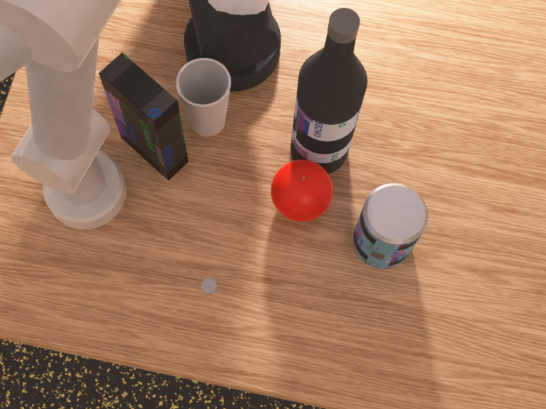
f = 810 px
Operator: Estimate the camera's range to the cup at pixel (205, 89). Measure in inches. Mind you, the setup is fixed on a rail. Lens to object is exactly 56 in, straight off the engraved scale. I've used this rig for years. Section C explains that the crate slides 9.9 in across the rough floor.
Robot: 56 in
